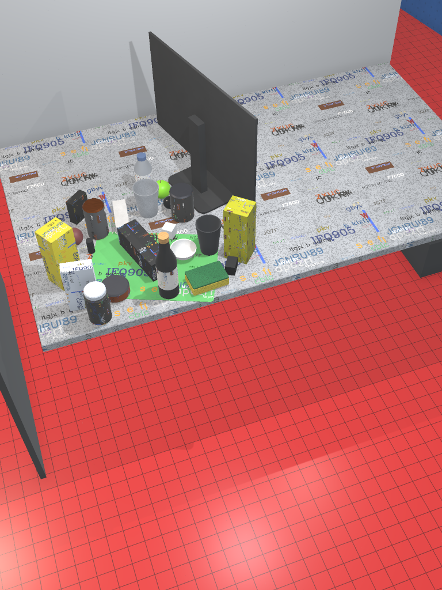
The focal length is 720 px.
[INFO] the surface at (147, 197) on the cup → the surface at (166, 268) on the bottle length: 0.3 meters
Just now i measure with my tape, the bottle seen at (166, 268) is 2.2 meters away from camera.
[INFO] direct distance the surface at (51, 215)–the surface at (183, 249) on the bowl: 0.5 meters
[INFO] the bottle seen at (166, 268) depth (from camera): 2.2 meters
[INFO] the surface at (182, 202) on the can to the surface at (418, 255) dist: 1.4 meters
